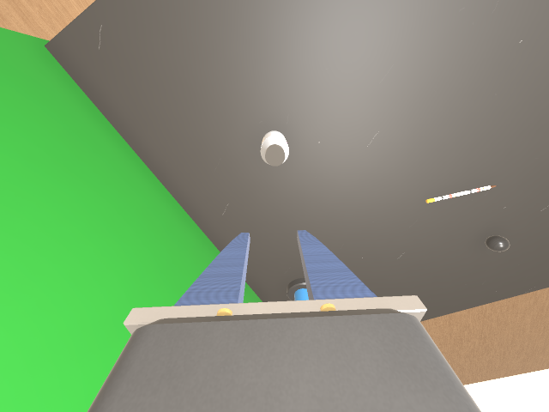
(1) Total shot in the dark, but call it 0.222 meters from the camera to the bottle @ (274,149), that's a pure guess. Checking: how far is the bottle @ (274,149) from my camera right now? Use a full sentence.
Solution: Measured from the camera, the bottle @ (274,149) is 0.278 meters away.
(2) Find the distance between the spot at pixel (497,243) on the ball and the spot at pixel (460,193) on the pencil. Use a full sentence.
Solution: Measured point to point, the spot at pixel (497,243) on the ball and the spot at pixel (460,193) on the pencil are 0.18 meters apart.
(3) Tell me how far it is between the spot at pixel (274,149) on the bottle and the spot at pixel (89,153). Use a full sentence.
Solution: Between the spot at pixel (274,149) on the bottle and the spot at pixel (89,153), the distance is 0.281 meters.
